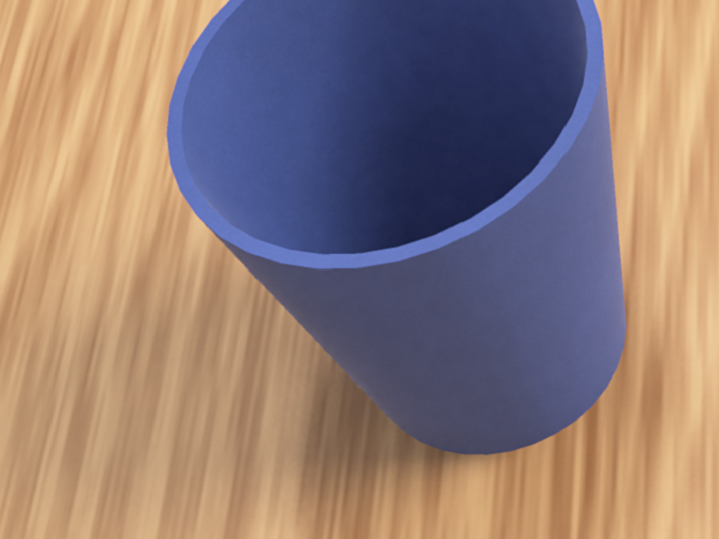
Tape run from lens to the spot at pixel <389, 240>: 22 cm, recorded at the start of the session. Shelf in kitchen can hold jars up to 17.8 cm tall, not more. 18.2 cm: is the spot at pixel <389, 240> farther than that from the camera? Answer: yes
